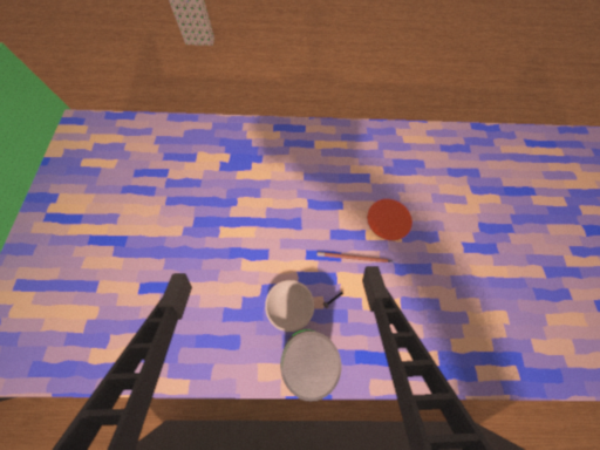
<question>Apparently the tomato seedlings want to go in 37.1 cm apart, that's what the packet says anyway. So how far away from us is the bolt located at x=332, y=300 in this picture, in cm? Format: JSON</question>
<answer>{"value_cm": 42.8}</answer>
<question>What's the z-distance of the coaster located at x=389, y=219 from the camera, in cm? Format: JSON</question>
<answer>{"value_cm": 48.9}</answer>
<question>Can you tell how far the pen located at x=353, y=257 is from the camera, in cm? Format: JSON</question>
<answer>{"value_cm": 45.7}</answer>
